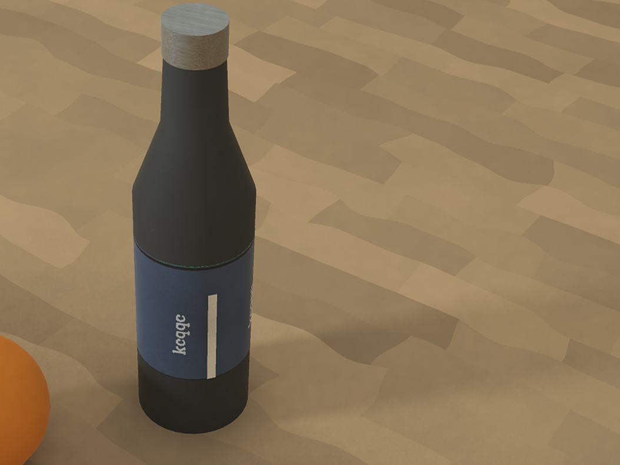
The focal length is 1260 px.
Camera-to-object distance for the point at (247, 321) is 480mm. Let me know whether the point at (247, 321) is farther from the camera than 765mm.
No
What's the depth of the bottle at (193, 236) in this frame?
436mm
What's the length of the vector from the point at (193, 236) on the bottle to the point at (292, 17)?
361mm
